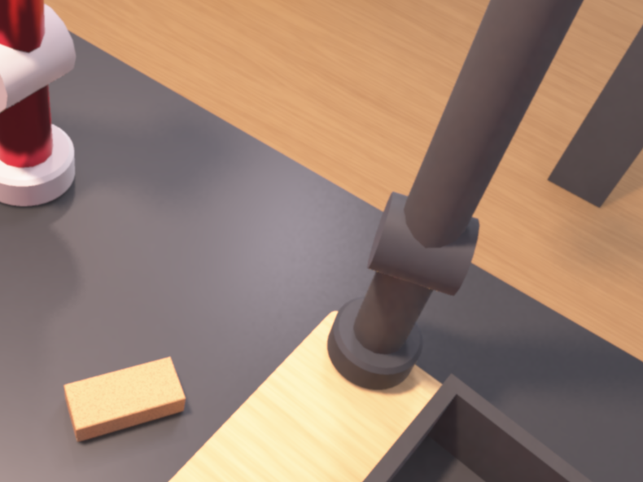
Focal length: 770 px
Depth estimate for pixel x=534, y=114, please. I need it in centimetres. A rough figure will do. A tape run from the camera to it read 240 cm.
240
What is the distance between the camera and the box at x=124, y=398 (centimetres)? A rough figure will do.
57
